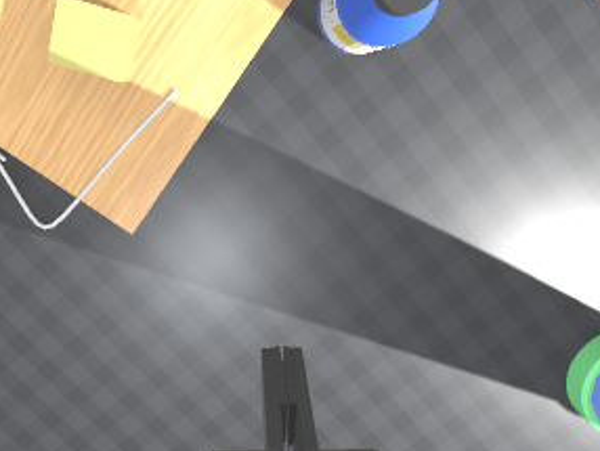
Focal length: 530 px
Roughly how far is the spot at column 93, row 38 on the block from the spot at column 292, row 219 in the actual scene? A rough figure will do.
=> 19 cm.
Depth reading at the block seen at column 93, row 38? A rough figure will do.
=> 33 cm.
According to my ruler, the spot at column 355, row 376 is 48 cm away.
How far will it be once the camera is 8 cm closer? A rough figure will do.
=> 40 cm.
